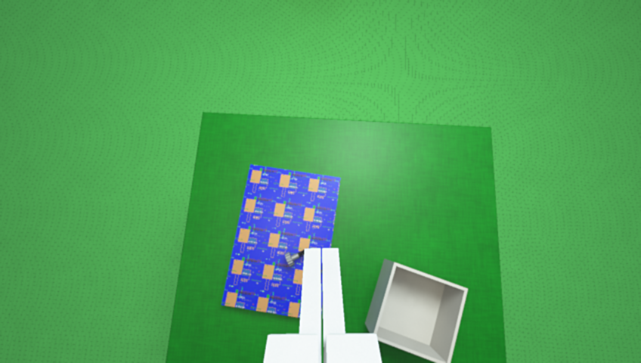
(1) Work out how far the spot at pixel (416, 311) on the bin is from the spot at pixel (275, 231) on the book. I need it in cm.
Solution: about 27cm
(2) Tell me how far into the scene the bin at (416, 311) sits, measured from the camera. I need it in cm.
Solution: about 45cm
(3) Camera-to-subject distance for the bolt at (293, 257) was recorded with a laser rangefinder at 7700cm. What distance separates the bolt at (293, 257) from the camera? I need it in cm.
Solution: About 44cm, going by the photo. Is 7700cm a typo?
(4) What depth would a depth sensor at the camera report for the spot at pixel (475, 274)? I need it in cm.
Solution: about 46cm
